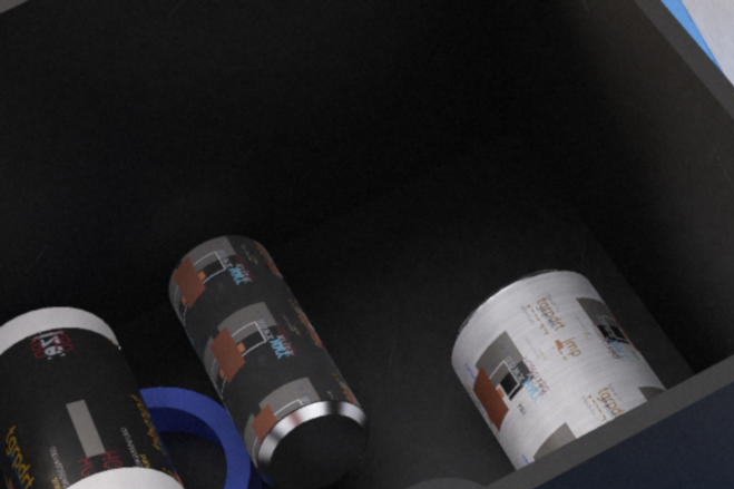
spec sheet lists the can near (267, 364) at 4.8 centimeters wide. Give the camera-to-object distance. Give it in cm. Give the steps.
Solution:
Real size = 4.8 cm (as stated)
Edge pixels: (216, 389), (317, 336)
Size in the image = sqrt((317 - 216)**2 + (389 - 336)**2) = 114 px
Focal length ~ 1600 px
Depth = focal length * real size / size in the image = 1600 * 4.8 / 114 = 67.4 cm
